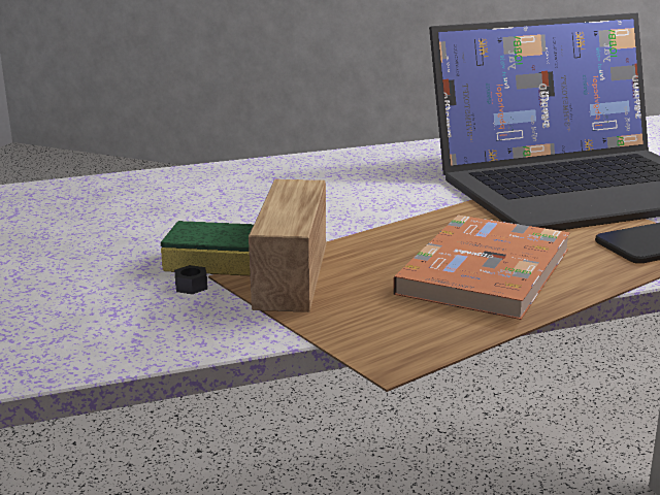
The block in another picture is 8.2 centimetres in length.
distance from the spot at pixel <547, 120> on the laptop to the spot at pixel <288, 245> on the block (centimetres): 57.2
